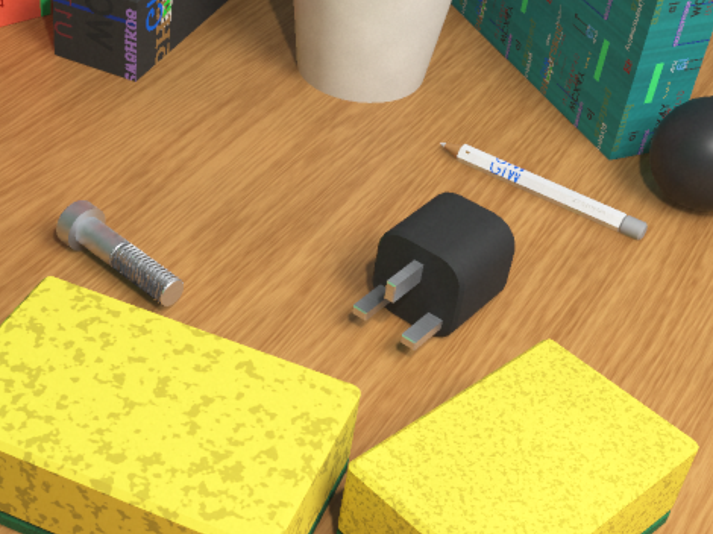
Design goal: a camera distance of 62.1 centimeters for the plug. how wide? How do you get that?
Depth ≈ 46.9 cm
Opposite edges: (381, 237), (487, 301)
Span in the image = √((487 - 381)² + (301 - 237)²) = 124 px
Focal length ≈ 1280 px
Physical span = depth · span in the image / focal length = 46.9 · 124 / 1280 = 4.5 cm
